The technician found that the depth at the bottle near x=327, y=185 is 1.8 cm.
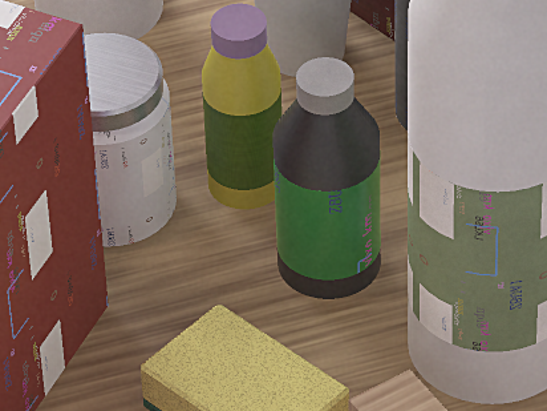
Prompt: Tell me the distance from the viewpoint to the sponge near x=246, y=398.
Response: ~1.72 m

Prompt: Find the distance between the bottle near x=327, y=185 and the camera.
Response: Roughly 1.75 m. The 1.8 cm figure must have the wrong number or unit.

